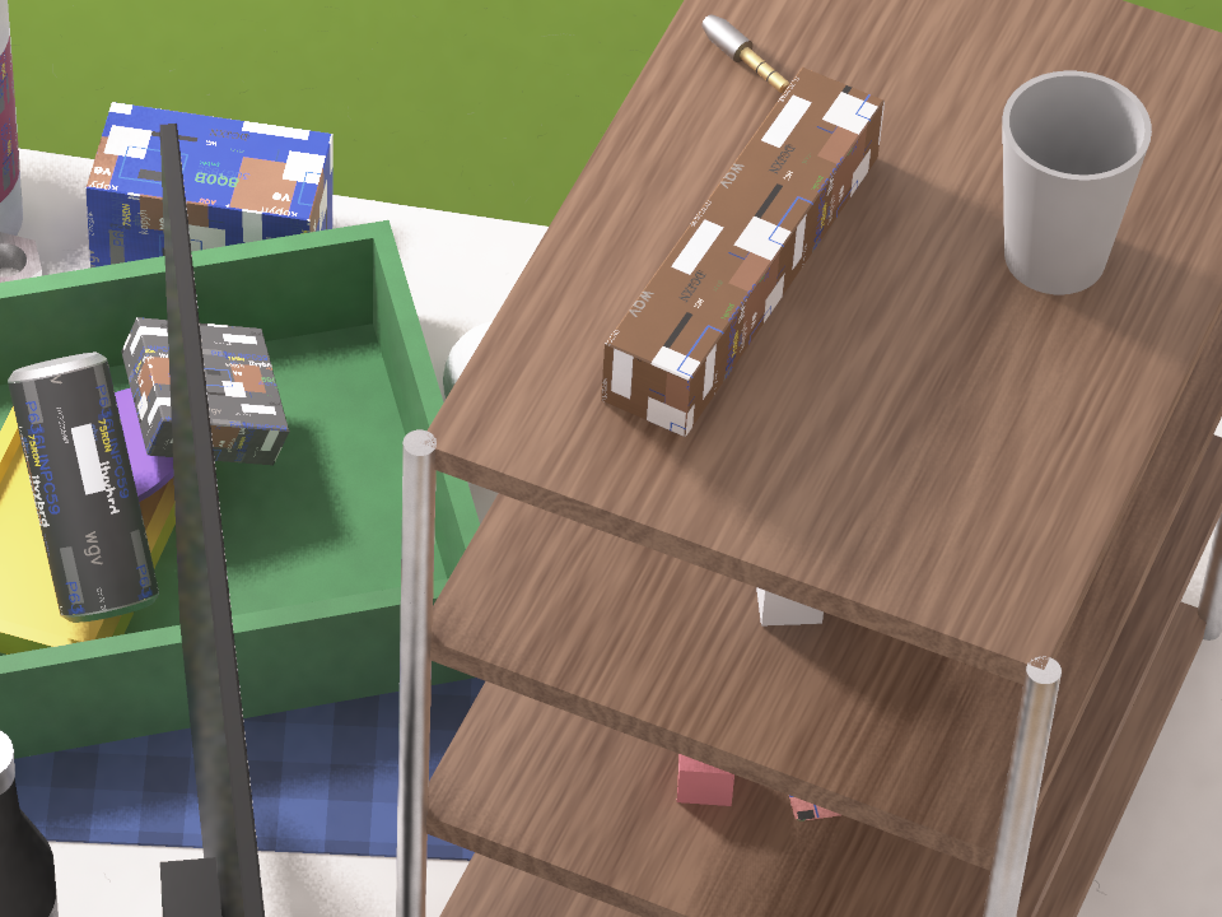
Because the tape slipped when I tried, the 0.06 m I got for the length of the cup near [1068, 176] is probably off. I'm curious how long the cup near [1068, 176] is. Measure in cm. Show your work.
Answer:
Depth ≈ 224.2 cm
Edges: (1076, 71), (1076, 291)
Size in the image = 291 - 71 = 220 px
Focal length ≈ 5040 px
Physical size = depth × size in the image / focal length = 224.2 × 220 / 5040 = 9.8 cm
